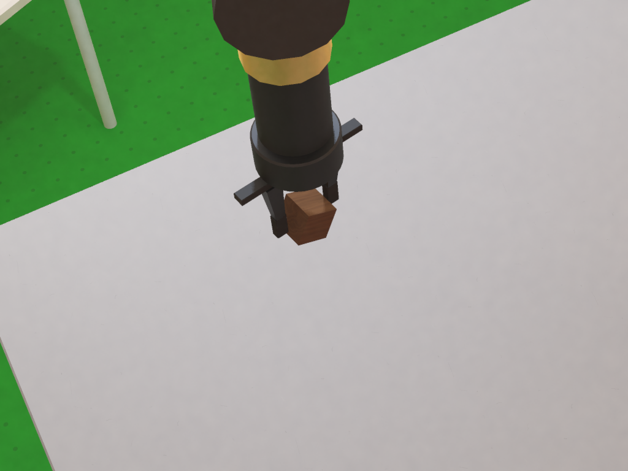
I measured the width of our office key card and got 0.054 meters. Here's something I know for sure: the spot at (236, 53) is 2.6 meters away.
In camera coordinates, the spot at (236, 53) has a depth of 2.6 meters.
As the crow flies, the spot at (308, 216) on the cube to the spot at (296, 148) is 0.09 meters.
